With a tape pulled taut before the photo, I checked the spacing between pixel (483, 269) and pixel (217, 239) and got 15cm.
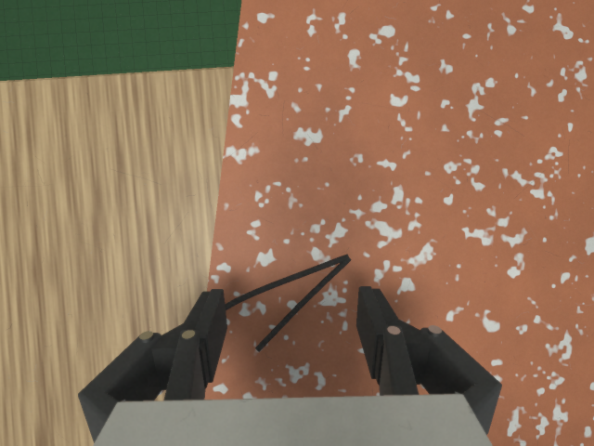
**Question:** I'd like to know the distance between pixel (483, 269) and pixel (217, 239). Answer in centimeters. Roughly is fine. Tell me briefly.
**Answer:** It comes to 15cm.

